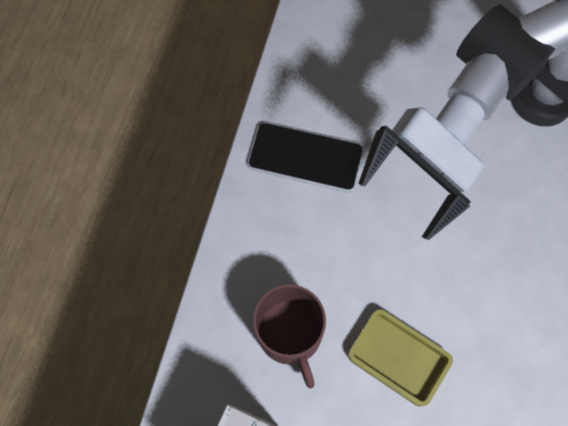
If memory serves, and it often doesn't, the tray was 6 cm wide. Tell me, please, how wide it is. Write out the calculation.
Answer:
Distance ≈ 82.6 cm
Endpoints: (384, 384), (417, 332)
Apparent size = sqrt((417 - 384)^2 + (384 - 332)^2) = 62 px
Focal length ≈ 650 px
Physical size = distance * apparent size / focal length = 82.6 * 62 / 650 = 7.9 cm
